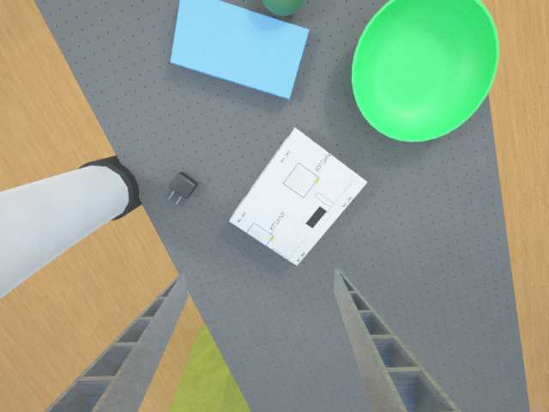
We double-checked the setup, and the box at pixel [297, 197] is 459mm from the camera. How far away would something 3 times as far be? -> 1377mm.
